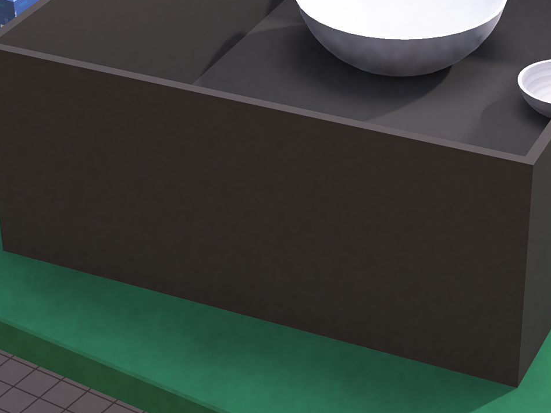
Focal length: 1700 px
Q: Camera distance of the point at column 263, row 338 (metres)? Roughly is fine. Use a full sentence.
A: The distance from the camera to the point at column 263, row 338 is 1.17 meters.
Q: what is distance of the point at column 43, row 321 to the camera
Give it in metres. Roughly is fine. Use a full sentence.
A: The z-distance from the camera to the point at column 43, row 321 is 1.19 meters.
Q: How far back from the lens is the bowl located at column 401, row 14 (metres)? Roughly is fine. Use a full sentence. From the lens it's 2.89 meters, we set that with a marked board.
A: Measured from the camera, the bowl located at column 401, row 14 is 2.89 meters away.
